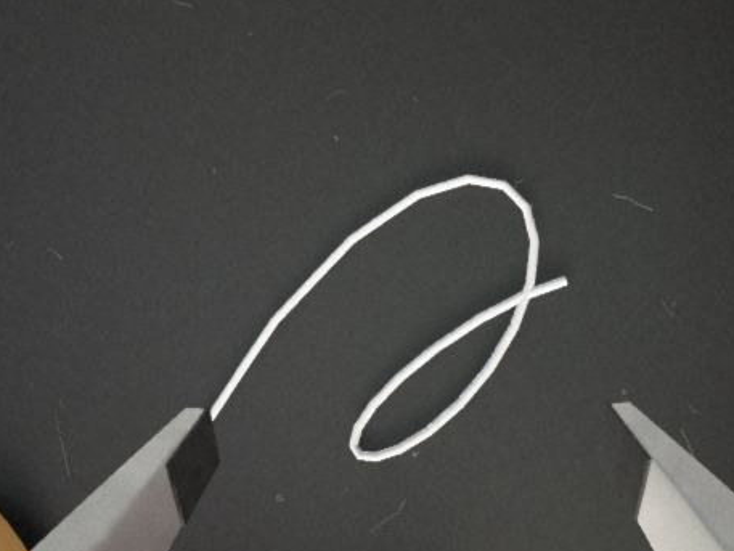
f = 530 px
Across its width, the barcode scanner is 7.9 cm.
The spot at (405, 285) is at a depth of 26.9 cm.
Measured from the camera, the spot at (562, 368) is 23.9 cm away.
